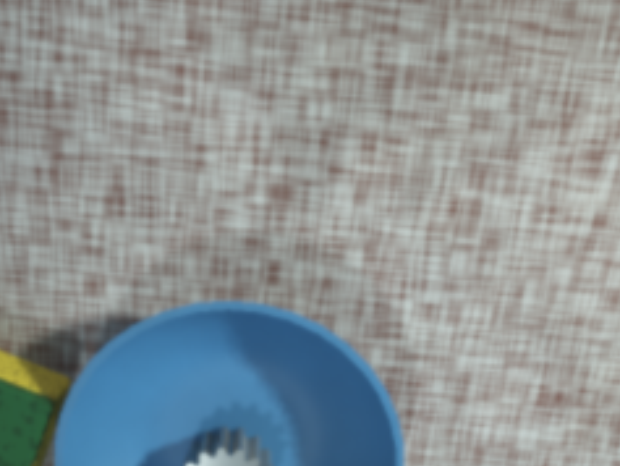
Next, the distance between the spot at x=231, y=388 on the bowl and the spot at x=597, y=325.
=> 141 mm
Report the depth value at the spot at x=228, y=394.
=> 229 mm
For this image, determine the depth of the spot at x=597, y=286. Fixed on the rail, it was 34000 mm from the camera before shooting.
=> About 240 mm, going by the photo. Is 34000 mm a typo?
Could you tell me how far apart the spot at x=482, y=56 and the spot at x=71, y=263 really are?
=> 161 mm
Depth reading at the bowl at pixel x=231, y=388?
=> 229 mm
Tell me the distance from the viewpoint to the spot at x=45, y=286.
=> 223 mm
